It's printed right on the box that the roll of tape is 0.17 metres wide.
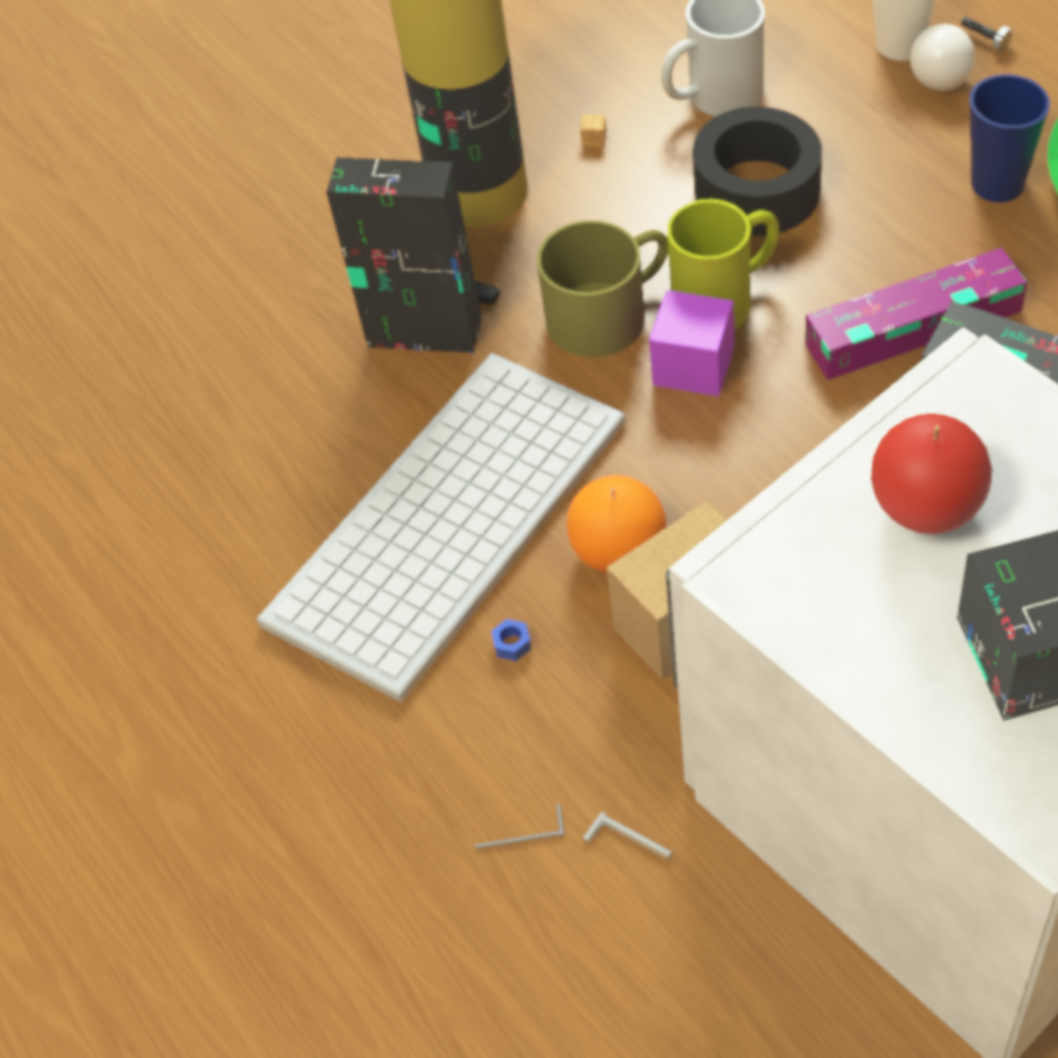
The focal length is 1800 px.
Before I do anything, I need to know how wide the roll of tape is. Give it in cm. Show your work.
Physical size = 17.0 cm (given)
So the width is 17.0 cm.
